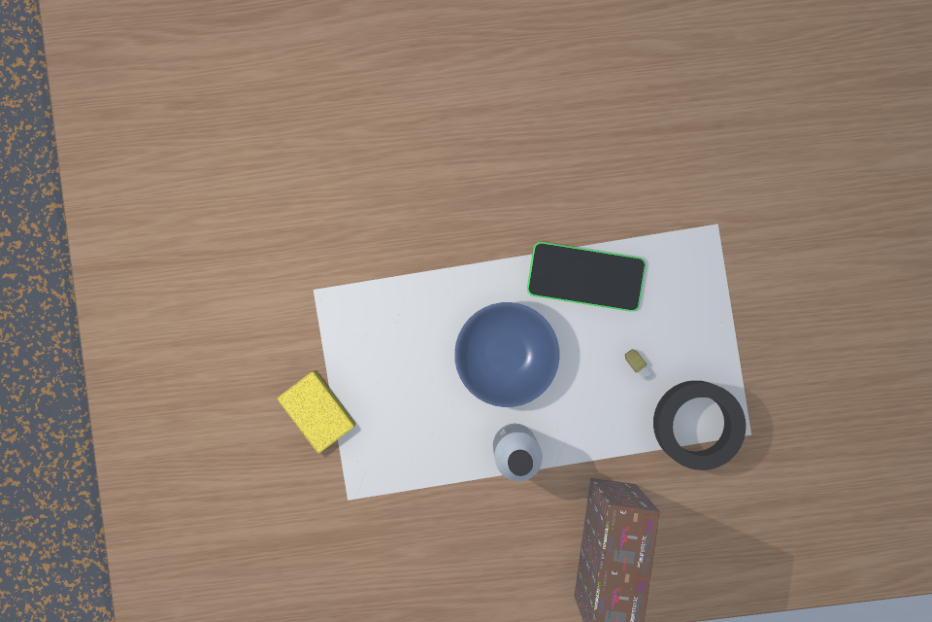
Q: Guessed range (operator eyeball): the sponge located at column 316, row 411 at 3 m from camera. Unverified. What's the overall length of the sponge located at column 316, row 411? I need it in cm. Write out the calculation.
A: Depth ~ 166.0 cm
Opposite edges: (296, 384), (337, 439)
Size in pixels = sqrt((337 - 296)**2 + (439 - 384)**2) = 69 px
Focal length ~ 1280 px
Physical size = depth * size in pixels / focal length = 166.0 * 69 / 1280 = 8.9 cm
